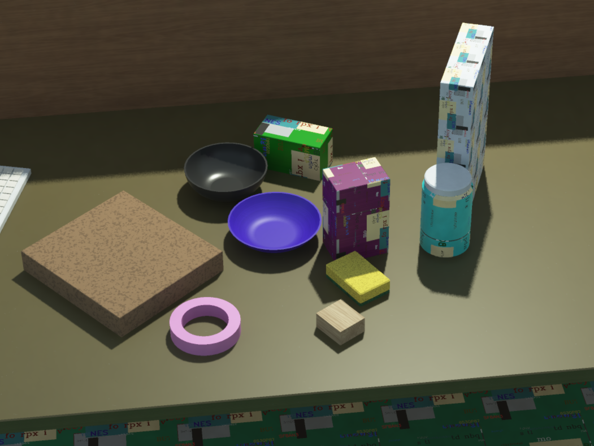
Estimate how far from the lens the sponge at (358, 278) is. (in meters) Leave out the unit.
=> 2.6
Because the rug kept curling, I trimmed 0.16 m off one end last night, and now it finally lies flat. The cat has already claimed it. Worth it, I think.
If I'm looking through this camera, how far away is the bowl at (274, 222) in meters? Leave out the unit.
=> 2.8
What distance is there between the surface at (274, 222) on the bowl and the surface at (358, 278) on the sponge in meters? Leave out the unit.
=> 0.2
